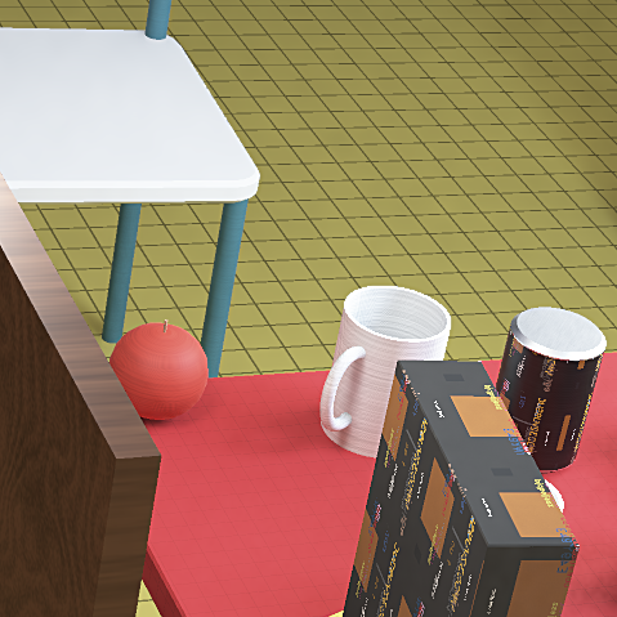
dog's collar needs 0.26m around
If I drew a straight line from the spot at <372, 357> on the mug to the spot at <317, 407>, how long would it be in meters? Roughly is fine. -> 0.1m
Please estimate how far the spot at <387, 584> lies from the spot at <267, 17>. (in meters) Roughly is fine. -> 3.2m
